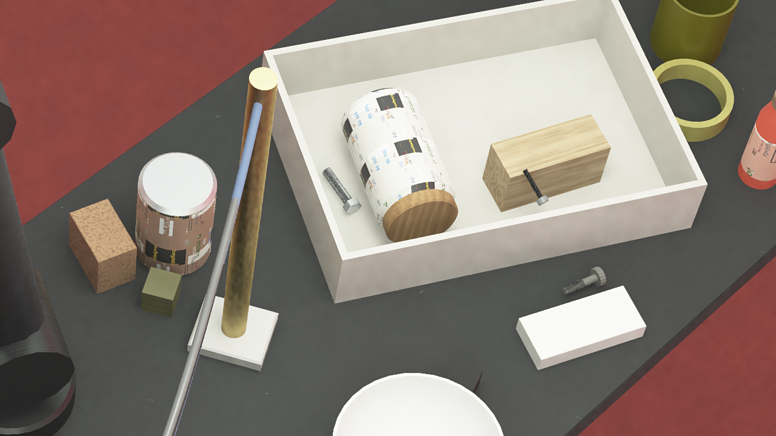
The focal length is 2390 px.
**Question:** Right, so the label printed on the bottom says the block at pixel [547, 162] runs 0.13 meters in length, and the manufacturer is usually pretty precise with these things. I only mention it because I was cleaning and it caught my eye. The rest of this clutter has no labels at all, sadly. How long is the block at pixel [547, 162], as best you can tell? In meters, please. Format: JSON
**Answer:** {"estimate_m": 0.13}

